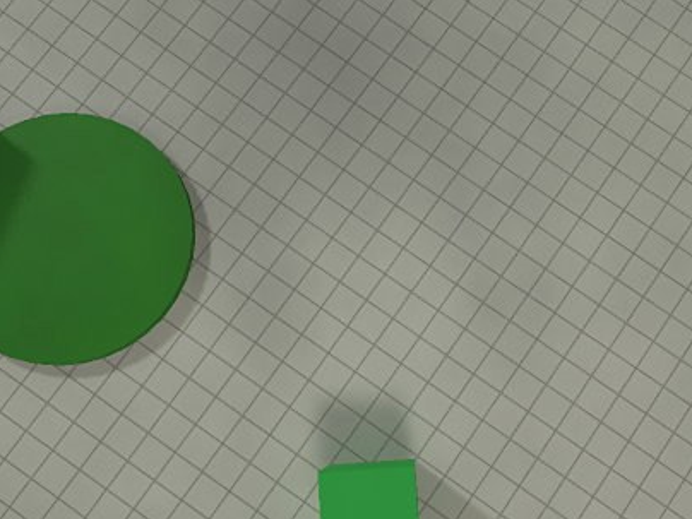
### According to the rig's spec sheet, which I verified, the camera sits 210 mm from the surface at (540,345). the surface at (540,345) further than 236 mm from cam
No.

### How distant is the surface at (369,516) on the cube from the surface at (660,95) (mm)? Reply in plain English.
It comes to 178 mm.

